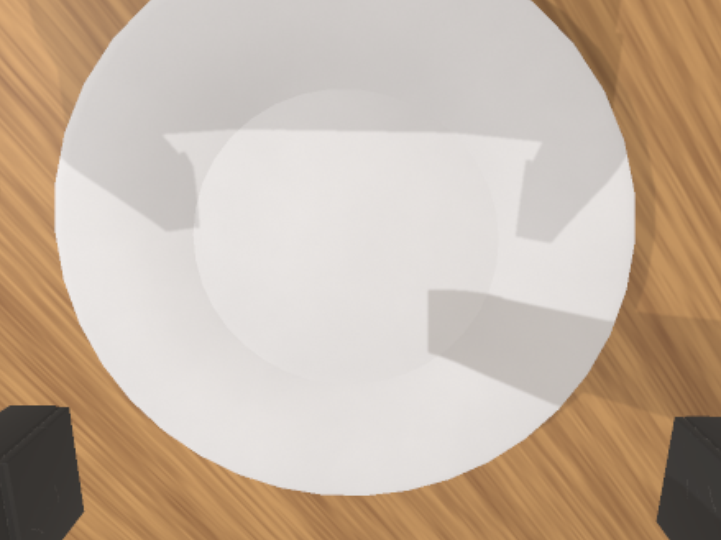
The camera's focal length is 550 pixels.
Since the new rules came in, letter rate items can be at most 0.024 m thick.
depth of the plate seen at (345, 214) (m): 0.2
